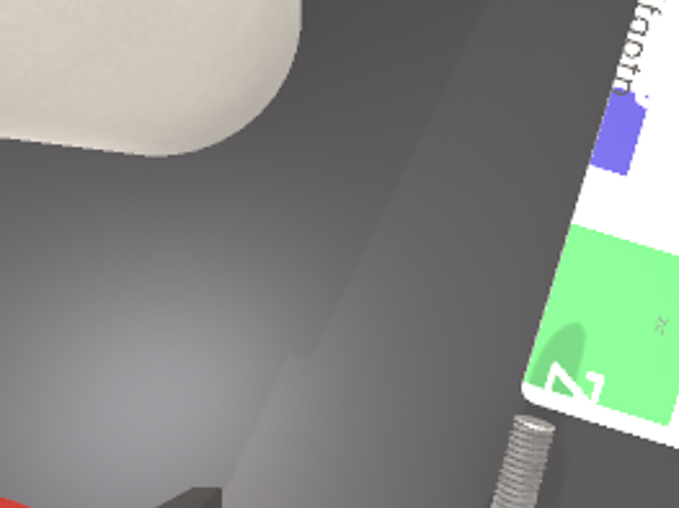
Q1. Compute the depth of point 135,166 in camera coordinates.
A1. 13.3 centimetres

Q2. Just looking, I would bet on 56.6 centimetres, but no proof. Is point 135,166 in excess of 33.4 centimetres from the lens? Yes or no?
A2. No

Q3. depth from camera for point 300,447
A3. 12.7 centimetres

